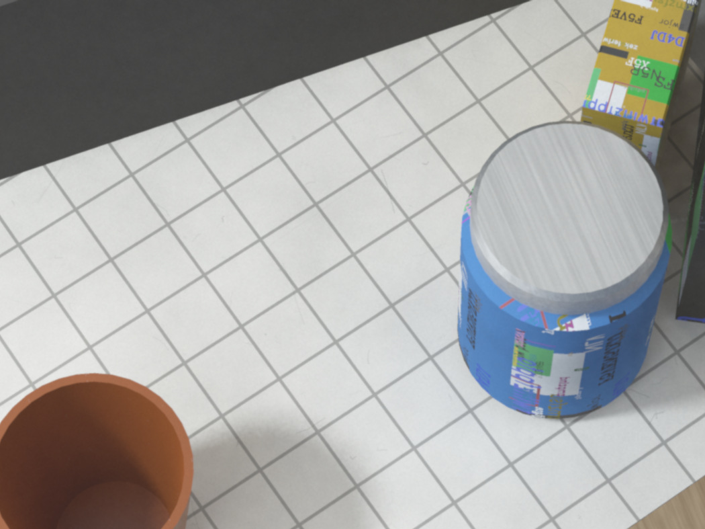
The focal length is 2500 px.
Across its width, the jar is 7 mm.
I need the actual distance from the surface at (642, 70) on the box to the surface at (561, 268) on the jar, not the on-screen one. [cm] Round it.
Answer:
Approximately 9 cm.
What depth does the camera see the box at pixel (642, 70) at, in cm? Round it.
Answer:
84 cm, roughly.
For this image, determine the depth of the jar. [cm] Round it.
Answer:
Estimated at 78 cm.
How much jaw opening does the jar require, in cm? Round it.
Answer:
7 mm can't be right. It looks like about 7 cm.
